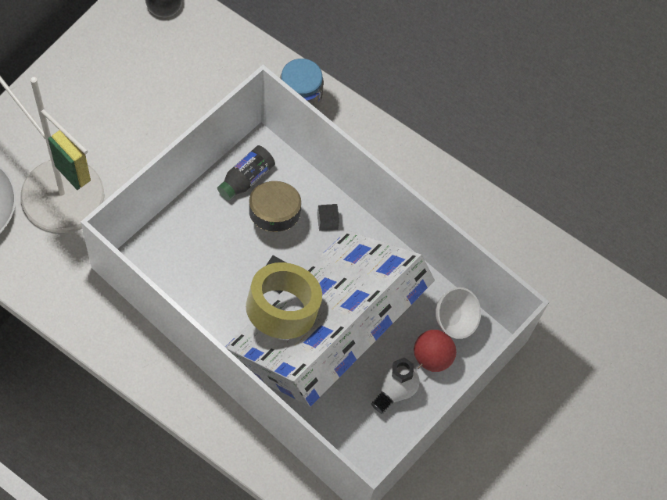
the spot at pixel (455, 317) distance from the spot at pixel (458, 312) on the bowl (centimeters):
1
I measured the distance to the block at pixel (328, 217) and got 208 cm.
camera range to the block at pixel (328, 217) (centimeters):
208
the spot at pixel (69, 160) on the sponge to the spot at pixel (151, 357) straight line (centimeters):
35
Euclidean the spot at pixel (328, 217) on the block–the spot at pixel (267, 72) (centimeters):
25
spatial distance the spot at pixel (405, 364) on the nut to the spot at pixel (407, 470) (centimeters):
16
